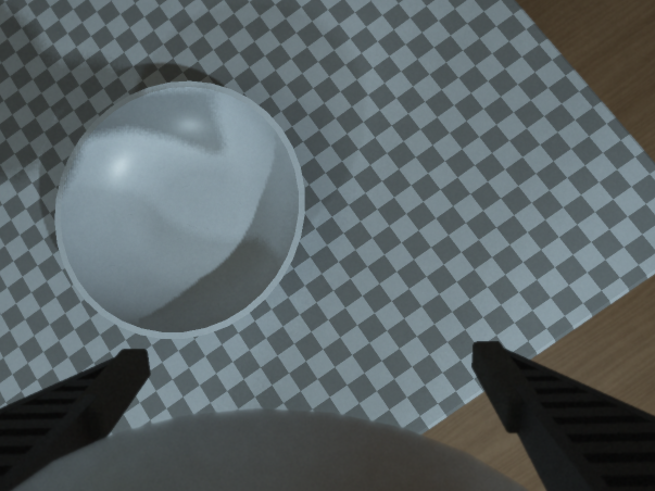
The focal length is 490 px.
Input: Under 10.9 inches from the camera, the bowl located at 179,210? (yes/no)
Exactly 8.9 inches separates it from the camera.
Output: Yes
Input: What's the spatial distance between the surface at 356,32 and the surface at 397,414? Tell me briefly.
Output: Straight line: 6.9 inches.
